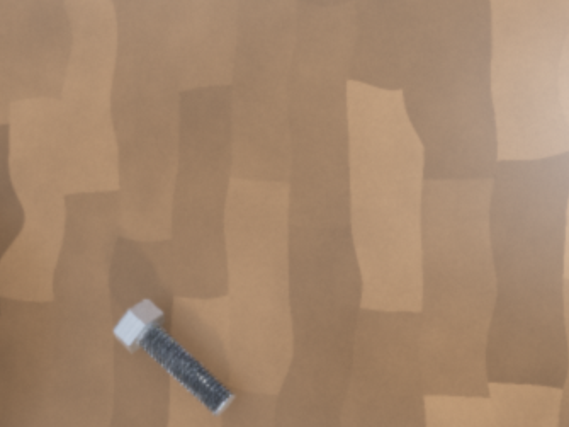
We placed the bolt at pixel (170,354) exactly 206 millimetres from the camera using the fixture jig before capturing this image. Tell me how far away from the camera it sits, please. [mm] 206 millimetres
